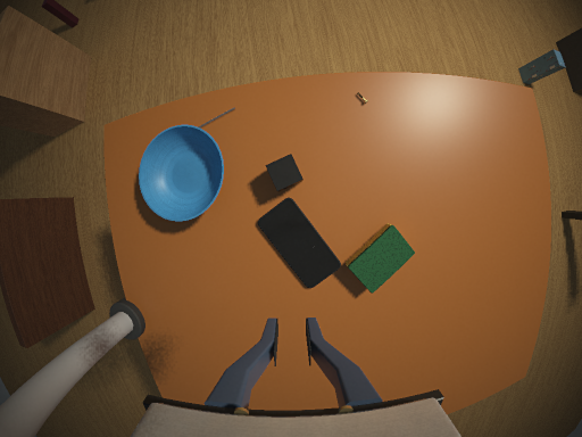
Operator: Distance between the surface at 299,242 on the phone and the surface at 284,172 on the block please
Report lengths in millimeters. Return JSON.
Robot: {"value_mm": 121}
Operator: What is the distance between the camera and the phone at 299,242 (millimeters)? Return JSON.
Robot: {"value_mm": 432}
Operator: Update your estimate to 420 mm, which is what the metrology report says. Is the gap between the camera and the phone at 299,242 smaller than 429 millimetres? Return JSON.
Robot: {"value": true}
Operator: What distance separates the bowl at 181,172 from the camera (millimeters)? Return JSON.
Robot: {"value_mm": 420}
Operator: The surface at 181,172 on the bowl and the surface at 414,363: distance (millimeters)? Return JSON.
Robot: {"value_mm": 591}
